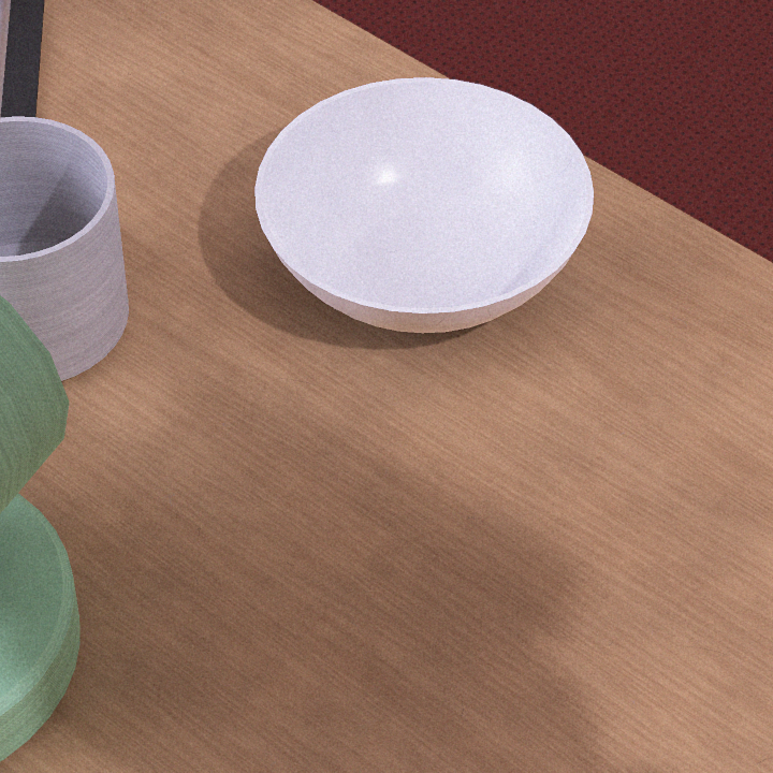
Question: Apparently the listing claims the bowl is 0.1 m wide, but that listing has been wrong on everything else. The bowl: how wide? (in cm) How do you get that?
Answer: Depth ~ 114.2 cm
Edge pixels: (256, 205), (592, 205)
Size in pixels = 592 - 256 = 336 px
Focal length ~ 2580 px
Physical size = depth * size in pixels / focal length = 114.2 * 336 / 2580 = 14.9 cm
